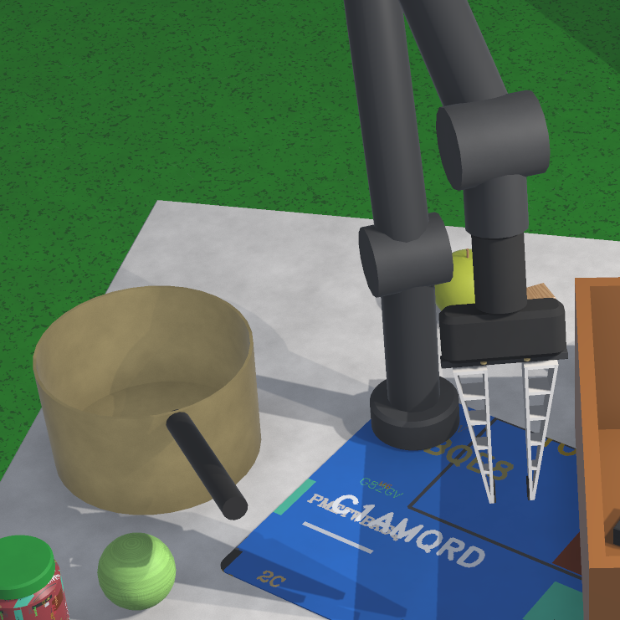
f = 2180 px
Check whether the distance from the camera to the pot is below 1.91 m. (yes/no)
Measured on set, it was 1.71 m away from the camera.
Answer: Yes
